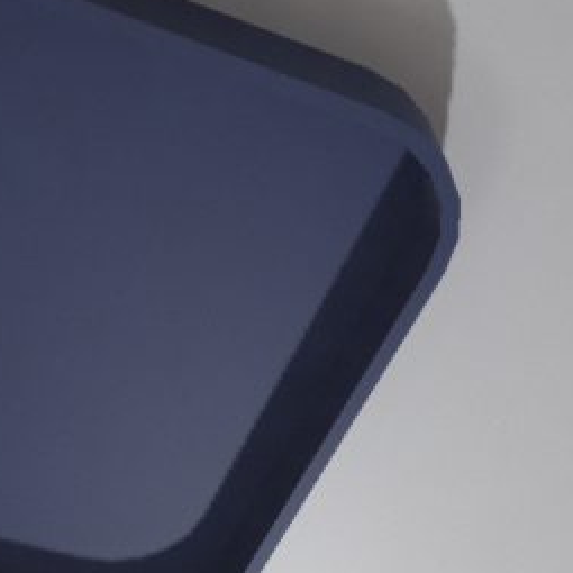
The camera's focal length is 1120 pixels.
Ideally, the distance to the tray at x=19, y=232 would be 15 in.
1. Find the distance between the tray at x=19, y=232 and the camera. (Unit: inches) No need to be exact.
About 13 in.
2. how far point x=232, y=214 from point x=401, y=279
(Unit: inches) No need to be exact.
About 2 in.
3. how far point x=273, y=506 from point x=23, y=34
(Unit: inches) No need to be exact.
About 7 in.
